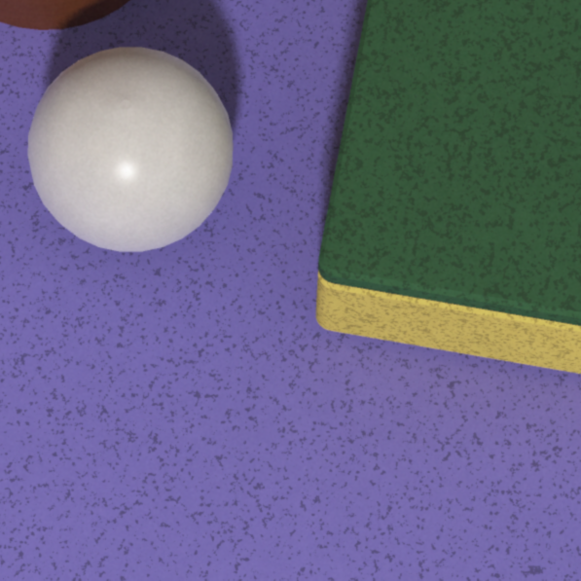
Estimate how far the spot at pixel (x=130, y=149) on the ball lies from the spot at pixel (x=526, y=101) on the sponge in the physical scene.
8.2 cm
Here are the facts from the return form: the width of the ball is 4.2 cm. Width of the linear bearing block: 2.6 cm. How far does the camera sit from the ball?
49.1 cm
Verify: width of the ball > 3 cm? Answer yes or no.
yes
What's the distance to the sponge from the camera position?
50.4 cm
